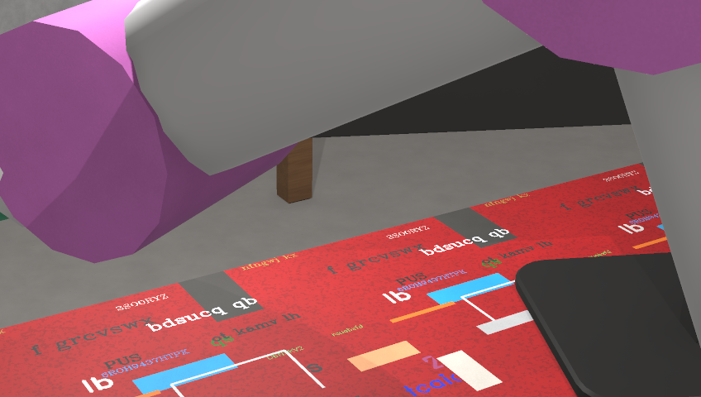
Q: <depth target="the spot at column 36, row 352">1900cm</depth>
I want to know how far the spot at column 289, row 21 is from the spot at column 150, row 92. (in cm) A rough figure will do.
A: About 9cm.
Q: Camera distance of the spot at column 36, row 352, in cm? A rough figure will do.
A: I think there's been a mix-up: it looks like 72cm, not 1900cm.
